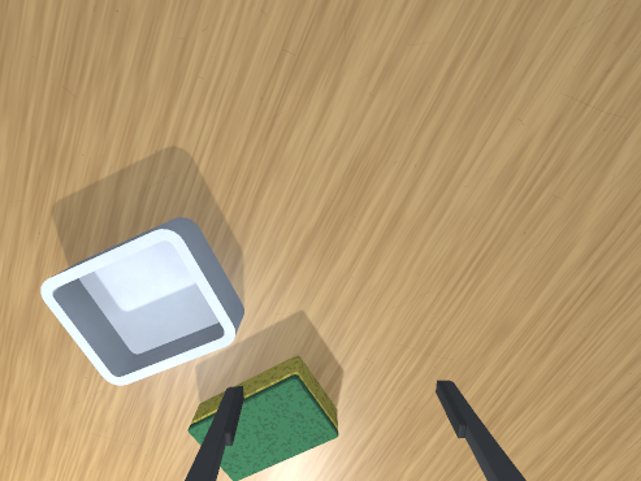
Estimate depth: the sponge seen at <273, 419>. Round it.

approximately 27 cm

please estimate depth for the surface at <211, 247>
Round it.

approximately 27 cm

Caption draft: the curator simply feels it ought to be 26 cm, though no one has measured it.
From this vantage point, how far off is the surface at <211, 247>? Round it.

approximately 27 cm

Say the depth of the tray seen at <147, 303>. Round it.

approximately 28 cm

